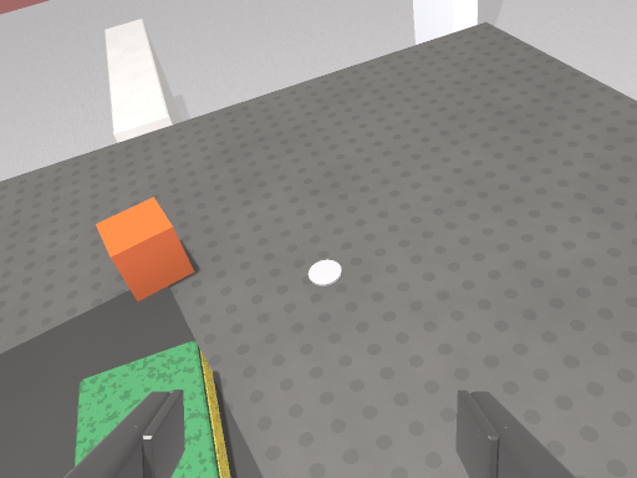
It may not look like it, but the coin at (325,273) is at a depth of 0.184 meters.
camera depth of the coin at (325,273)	0.184 meters
